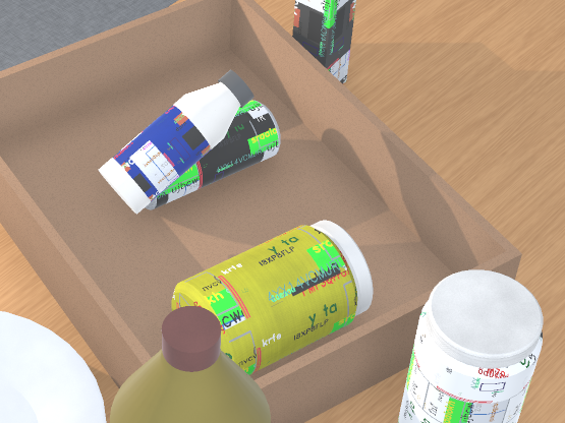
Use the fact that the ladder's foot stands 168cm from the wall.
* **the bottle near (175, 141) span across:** 5cm
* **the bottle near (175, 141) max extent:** 14cm
